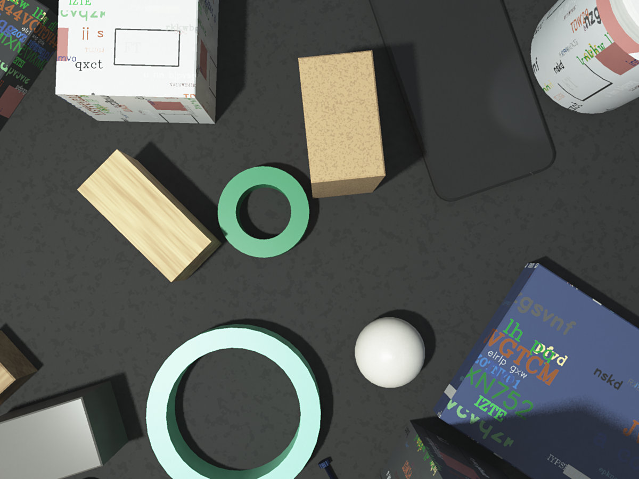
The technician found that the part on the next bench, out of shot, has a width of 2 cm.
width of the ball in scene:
4 cm.
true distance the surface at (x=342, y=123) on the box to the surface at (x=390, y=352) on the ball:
13 cm.
